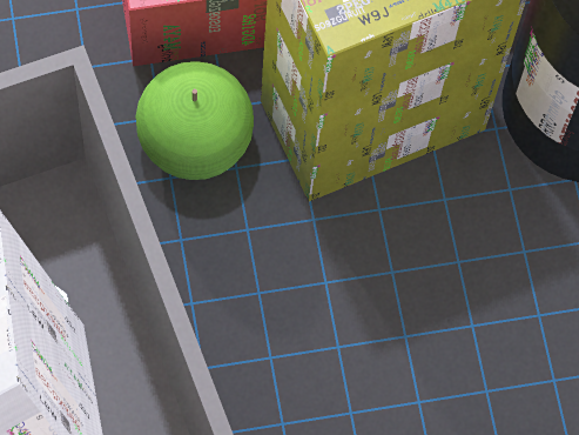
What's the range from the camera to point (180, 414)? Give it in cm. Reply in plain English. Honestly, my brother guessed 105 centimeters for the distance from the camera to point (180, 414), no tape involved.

Seen from the camera, point (180, 414) lies at a depth of 107.9 cm.

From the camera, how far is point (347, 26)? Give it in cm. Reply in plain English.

In camera coordinates, point (347, 26) has a depth of 95.8 cm.

